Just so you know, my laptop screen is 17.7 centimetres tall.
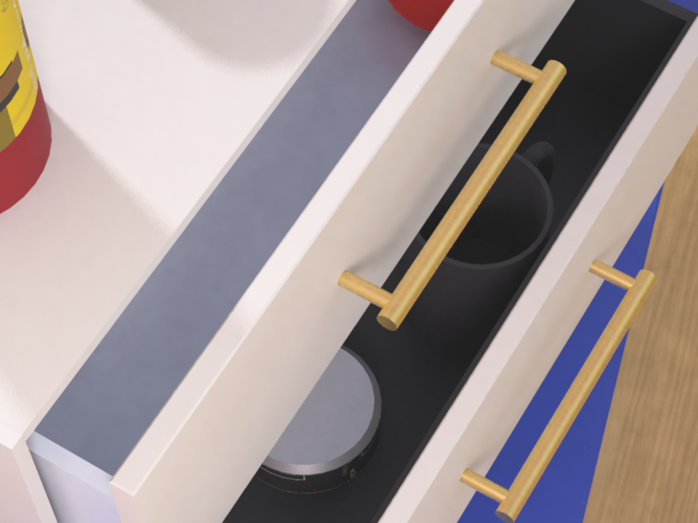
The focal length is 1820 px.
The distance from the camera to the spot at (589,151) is 113.1 centimetres.
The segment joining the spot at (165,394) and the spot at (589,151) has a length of 36.6 centimetres.
